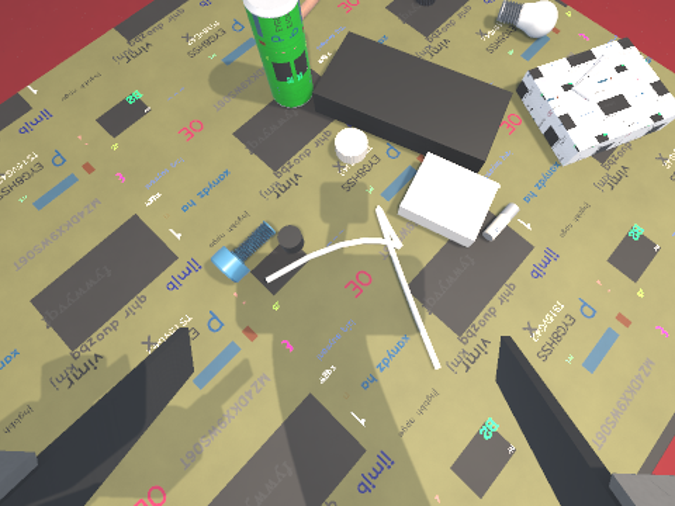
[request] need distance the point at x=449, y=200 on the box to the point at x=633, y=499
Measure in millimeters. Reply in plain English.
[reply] Close to 358 millimeters.
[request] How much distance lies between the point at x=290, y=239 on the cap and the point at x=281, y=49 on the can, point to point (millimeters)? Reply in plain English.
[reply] Just about 196 millimeters.
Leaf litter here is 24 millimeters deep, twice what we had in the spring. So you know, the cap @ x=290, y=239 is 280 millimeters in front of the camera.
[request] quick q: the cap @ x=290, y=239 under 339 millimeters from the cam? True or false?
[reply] true
